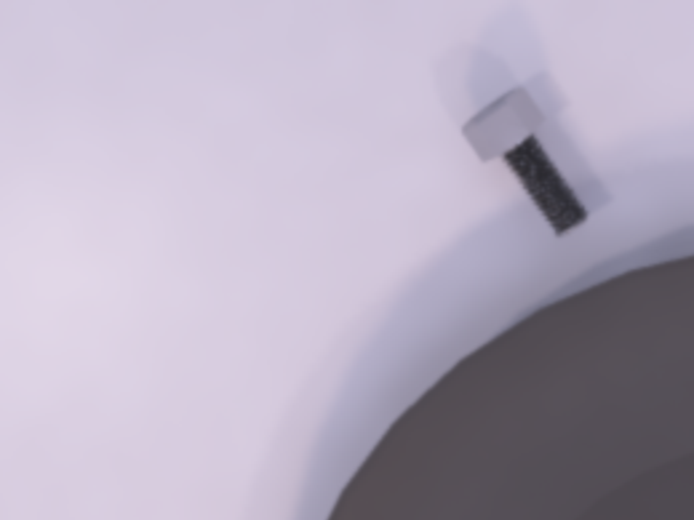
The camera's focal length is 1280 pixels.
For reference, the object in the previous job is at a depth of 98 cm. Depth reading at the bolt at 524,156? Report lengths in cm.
29 cm
